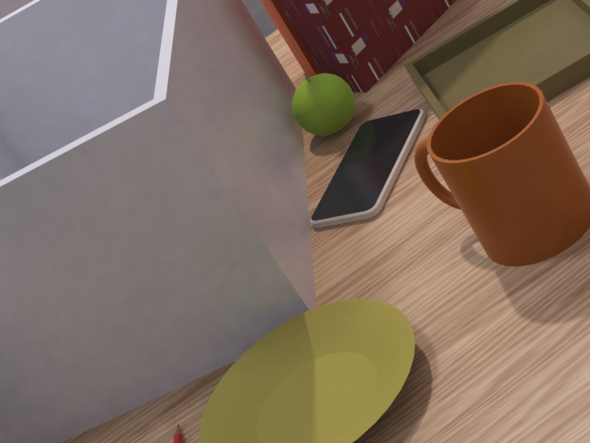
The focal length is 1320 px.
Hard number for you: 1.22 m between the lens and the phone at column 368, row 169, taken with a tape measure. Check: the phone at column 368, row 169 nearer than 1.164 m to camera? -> no
